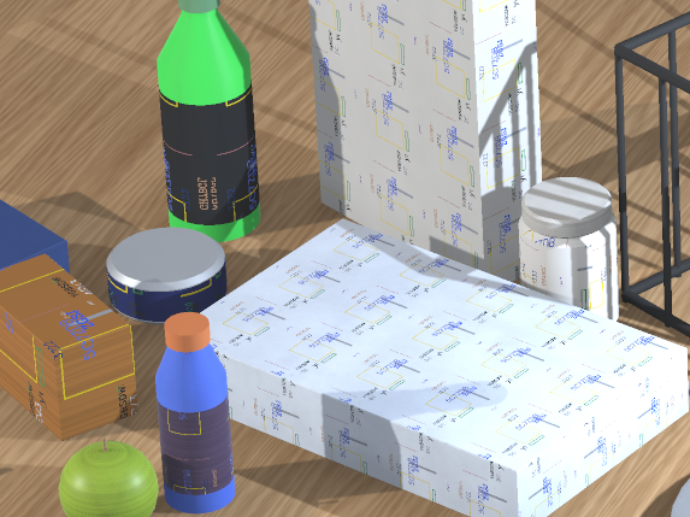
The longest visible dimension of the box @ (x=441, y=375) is 32 cm.
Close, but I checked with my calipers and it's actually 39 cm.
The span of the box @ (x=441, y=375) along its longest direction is 39 cm.
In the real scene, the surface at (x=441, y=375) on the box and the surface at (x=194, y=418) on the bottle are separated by 23 cm, point to point.
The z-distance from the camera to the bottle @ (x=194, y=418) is 463 cm.
